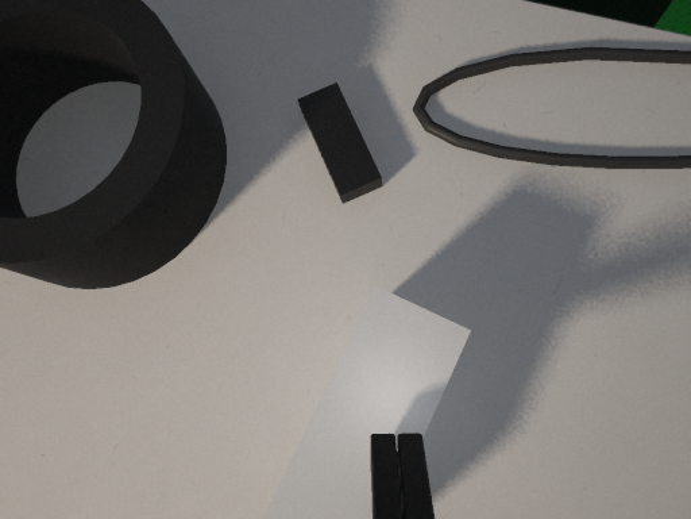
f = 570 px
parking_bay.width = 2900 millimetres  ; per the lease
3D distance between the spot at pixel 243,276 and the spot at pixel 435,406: 93 millimetres
